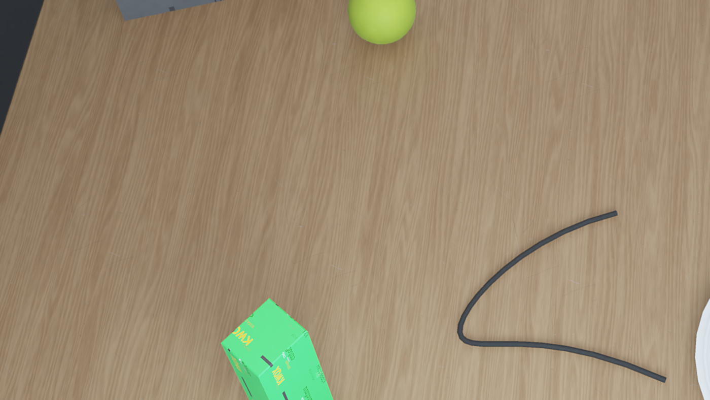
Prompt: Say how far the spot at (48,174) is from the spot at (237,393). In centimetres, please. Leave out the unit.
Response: 29.9

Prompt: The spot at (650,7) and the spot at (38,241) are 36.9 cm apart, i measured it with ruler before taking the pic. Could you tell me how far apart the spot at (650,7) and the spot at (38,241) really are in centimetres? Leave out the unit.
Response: 36.9

